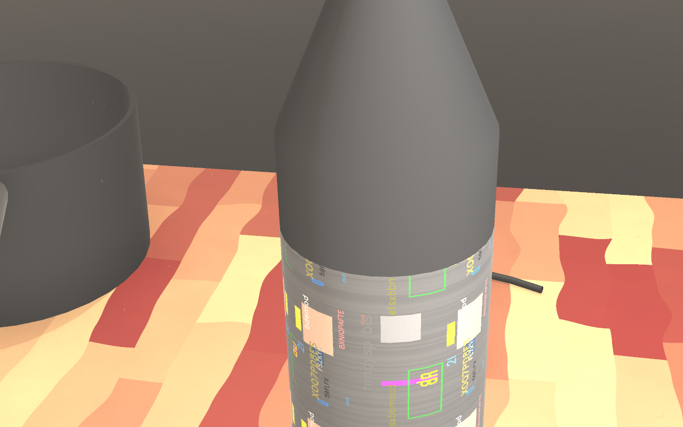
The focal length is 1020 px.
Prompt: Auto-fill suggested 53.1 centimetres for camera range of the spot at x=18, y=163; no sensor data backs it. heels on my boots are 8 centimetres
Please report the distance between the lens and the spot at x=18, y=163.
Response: 69.6 centimetres.

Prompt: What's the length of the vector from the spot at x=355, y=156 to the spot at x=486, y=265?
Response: 7 centimetres.

